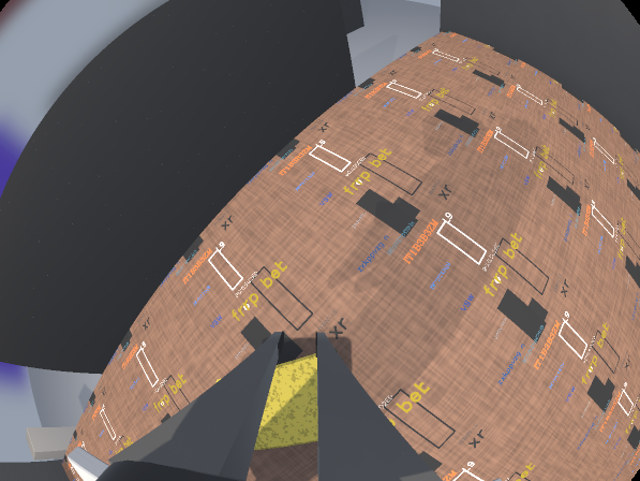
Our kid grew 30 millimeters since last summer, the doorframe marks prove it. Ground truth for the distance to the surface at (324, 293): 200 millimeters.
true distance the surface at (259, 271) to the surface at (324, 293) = 65 millimeters
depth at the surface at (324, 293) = 200 millimeters
